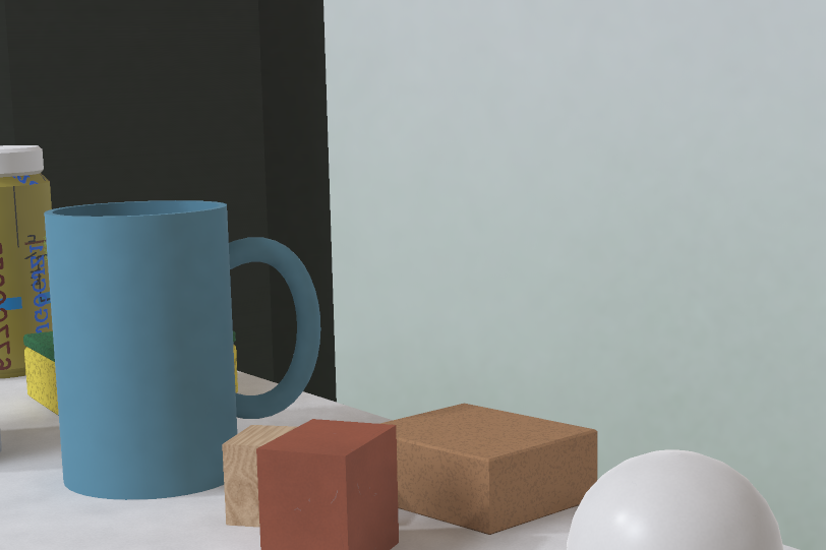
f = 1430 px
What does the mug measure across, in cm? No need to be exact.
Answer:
11 centimetres
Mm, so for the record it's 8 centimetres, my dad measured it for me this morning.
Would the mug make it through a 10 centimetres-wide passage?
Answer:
yes
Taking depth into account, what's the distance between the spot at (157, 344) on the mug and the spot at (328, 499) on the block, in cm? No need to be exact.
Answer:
9 centimetres
